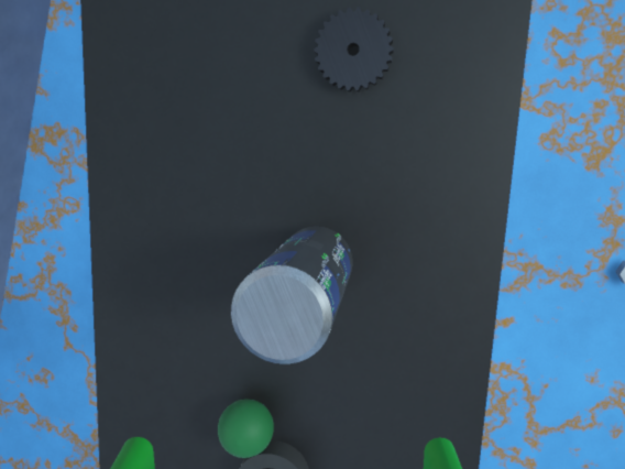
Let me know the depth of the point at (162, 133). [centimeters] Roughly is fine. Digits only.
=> 40
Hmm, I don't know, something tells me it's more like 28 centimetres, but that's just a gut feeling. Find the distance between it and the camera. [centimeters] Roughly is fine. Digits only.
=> 40
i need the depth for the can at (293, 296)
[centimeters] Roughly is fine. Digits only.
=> 27
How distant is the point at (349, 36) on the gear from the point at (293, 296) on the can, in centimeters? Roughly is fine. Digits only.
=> 19
